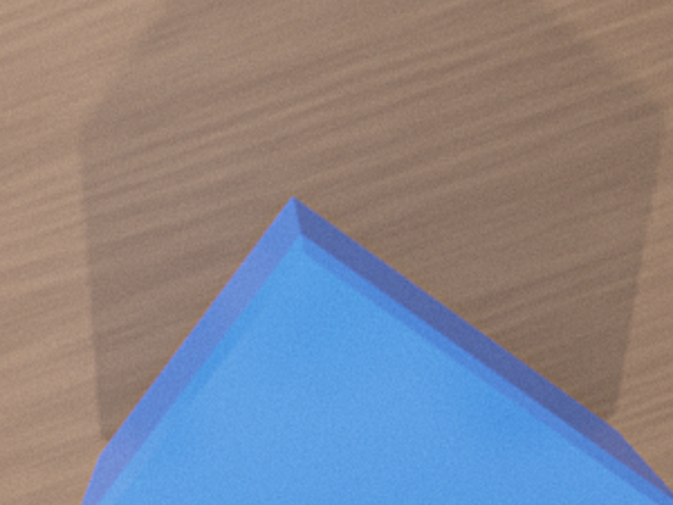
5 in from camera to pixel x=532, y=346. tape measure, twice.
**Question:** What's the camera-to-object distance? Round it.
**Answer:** 5 in

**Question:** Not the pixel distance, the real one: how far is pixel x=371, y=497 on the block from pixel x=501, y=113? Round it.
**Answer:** 2 in

